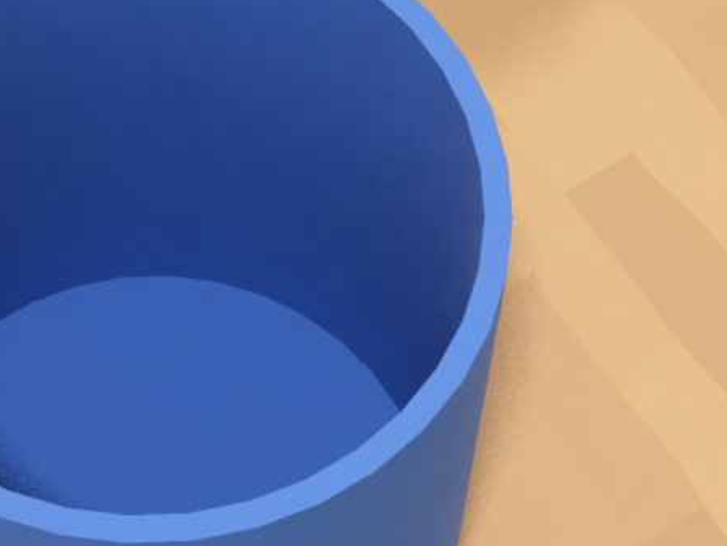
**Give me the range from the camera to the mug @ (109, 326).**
Approx. 45.3 cm

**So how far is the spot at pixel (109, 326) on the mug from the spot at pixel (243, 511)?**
Approx. 11.1 cm

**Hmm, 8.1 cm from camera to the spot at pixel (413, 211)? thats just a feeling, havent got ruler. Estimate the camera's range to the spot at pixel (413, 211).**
Approx. 40.3 cm

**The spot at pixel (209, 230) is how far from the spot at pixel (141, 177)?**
Approx. 1.6 cm

